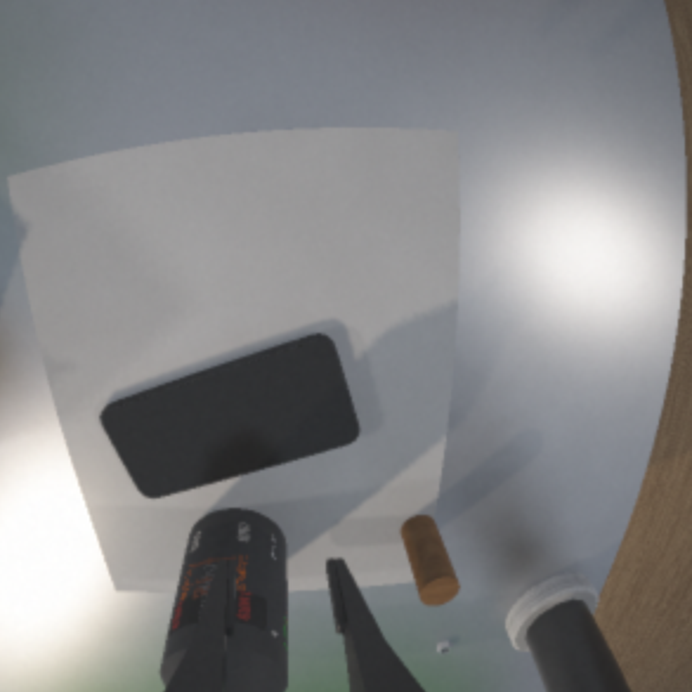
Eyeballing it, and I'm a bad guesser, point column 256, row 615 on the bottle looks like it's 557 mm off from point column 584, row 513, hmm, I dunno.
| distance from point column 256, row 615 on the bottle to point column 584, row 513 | 267 mm |
